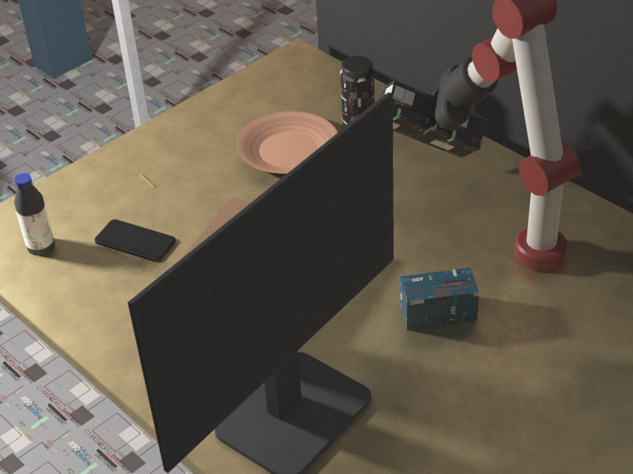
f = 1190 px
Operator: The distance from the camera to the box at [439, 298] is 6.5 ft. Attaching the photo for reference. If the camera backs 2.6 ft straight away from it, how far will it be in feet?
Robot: 9.1 ft.
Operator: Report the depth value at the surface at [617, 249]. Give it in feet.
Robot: 7 ft.
